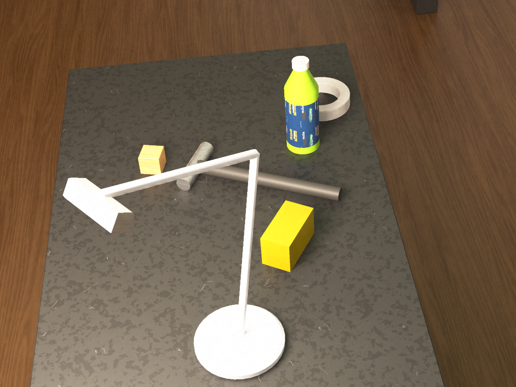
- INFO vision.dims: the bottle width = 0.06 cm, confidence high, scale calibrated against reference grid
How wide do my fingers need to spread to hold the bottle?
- About 0.06 m, going by the photo. Is 0.06 cm a typo?
